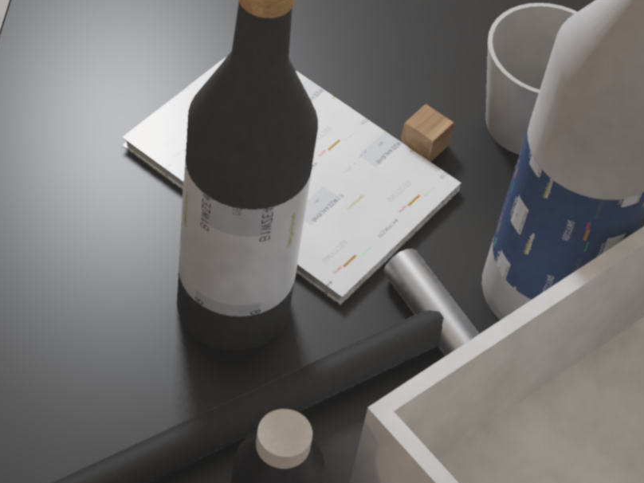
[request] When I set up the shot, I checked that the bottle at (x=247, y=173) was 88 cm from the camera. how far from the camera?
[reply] The depth at the bottle at (x=247, y=173) is 88 cm.
